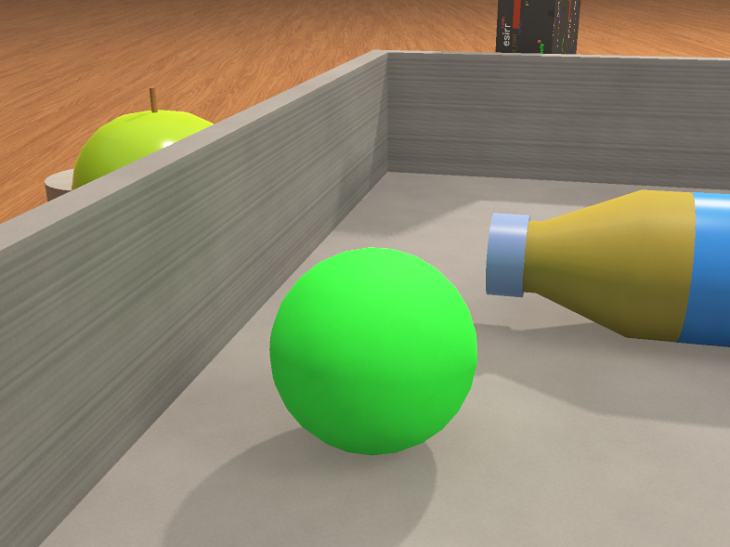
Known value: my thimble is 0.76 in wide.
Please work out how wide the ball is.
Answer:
2.1 in.
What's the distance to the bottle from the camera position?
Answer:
11.1 in.
